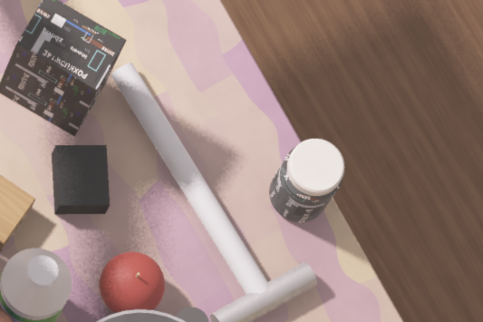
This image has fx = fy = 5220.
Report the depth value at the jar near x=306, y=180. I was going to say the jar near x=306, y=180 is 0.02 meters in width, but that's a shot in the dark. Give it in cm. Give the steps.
Real span ≈ 6.0 cm
Edge pixels: (281, 163), (332, 197)
Span in pixels = sqrt((332 - 281)^2 + (197 - 163)^2) = 61 px
Depth = focal length * real span / span in pixels = 5220 * 6.0 / 61 = 513.4 cm
